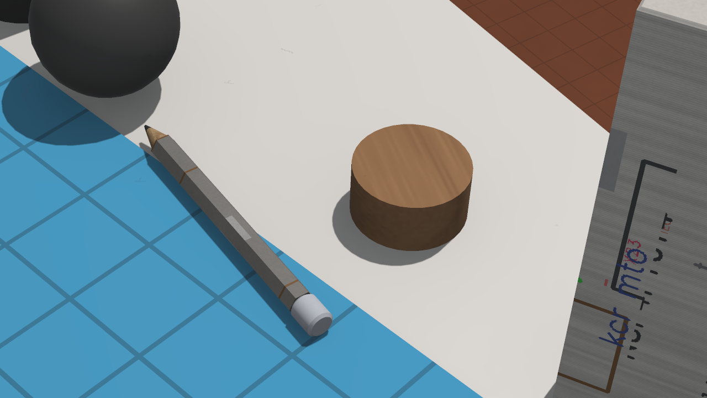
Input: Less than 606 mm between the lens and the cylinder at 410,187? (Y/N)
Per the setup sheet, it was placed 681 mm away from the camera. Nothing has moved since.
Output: N.
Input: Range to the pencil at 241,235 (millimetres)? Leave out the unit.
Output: 675
